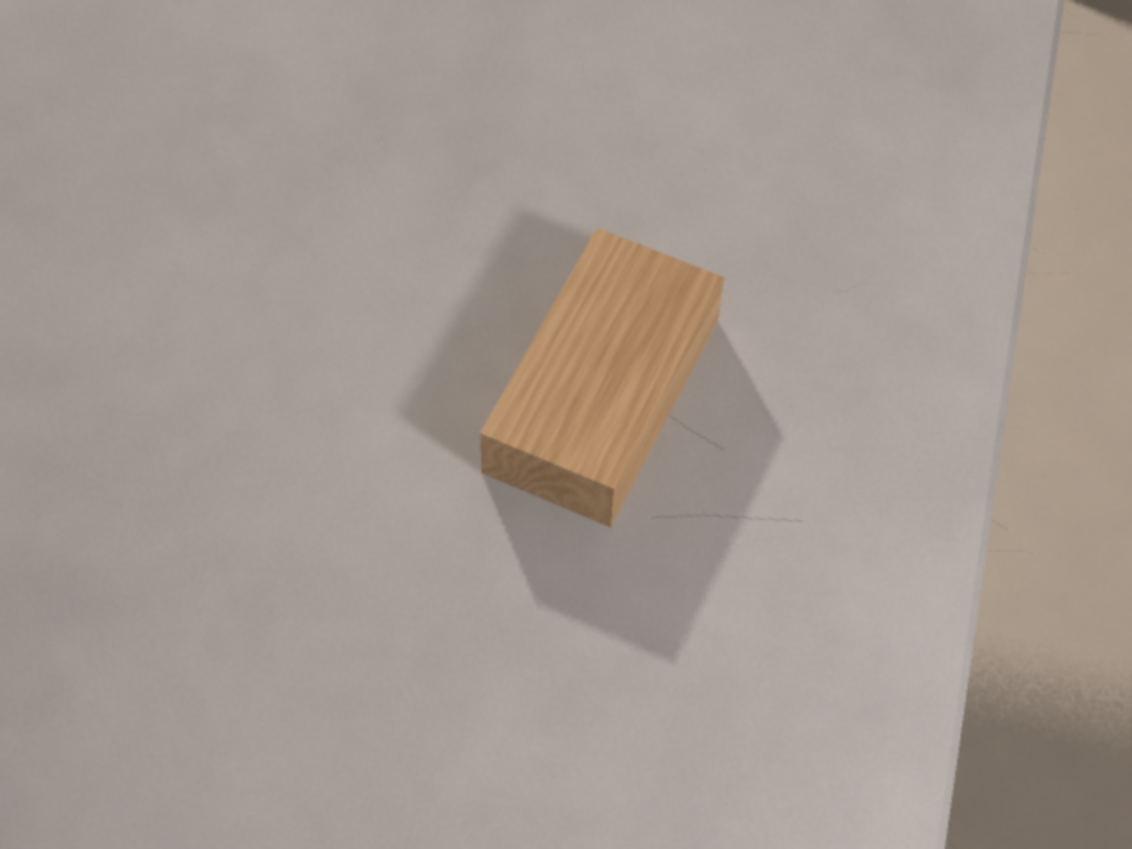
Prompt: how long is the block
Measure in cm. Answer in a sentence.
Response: It comes to about 6.9 centimeters.

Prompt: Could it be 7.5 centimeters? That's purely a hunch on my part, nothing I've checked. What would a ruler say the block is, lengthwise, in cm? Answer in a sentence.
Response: I'd put the block at 6.9 centimeters.

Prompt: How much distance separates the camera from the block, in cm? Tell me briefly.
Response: Roughly 51.2 centimeters.

